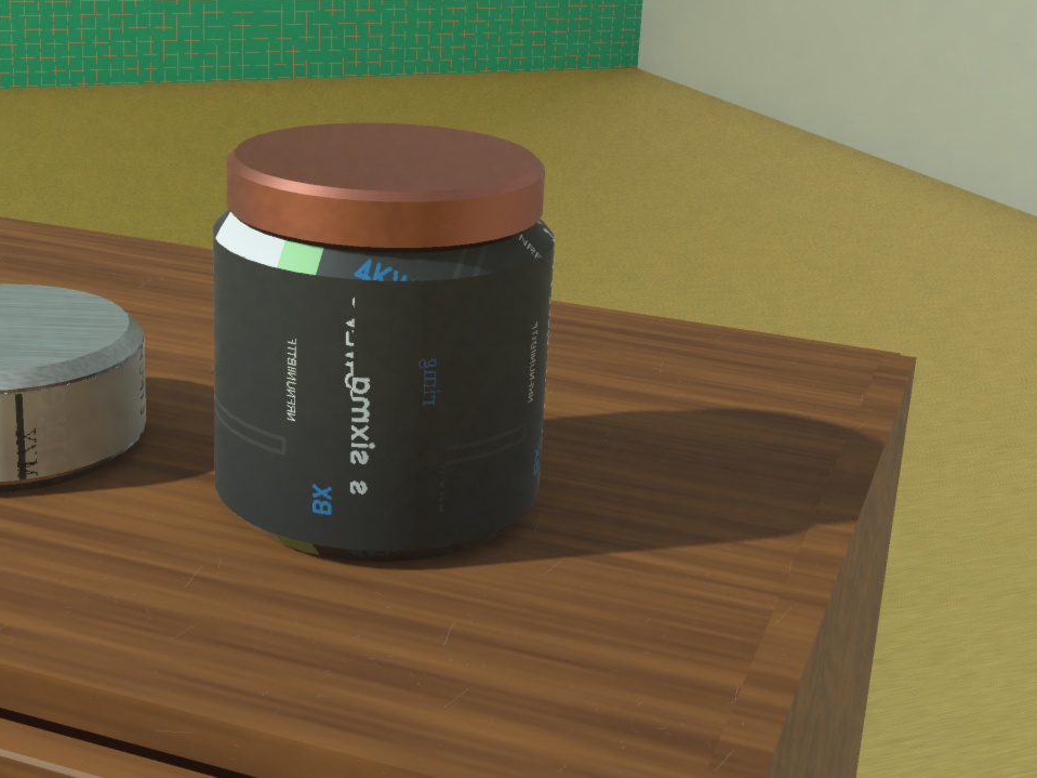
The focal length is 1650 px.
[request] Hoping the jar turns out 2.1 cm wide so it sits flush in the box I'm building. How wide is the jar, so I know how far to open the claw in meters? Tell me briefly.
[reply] About 0.084m.
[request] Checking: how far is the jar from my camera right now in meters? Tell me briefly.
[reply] Its depth is about 0.388m.
